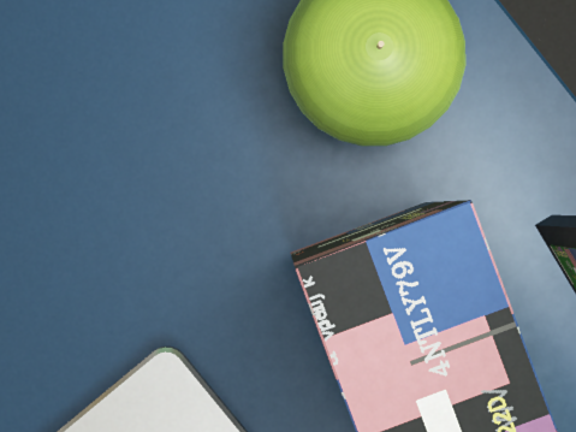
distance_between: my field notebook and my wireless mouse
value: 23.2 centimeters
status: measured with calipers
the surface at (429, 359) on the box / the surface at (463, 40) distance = 17.8 centimeters.
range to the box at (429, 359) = 55.1 centimeters.
